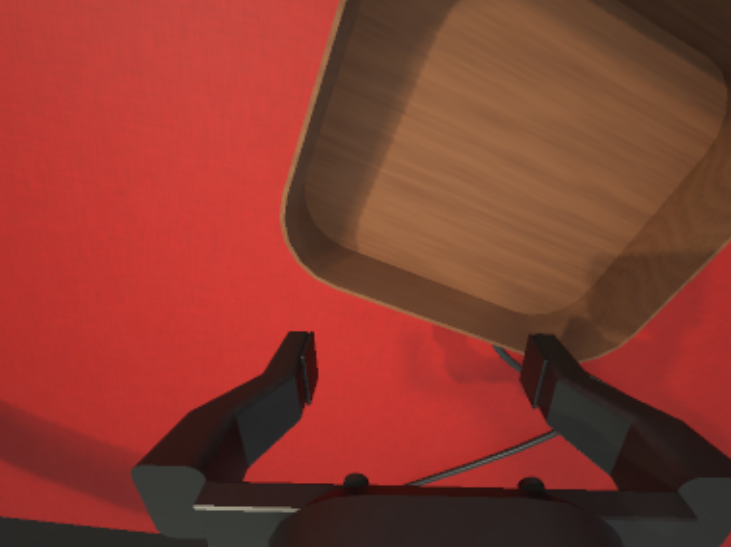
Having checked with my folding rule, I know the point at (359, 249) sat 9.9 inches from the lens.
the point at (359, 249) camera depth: 9.9 inches.
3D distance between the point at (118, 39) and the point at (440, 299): 9.8 inches.
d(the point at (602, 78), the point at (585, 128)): 1.1 inches.
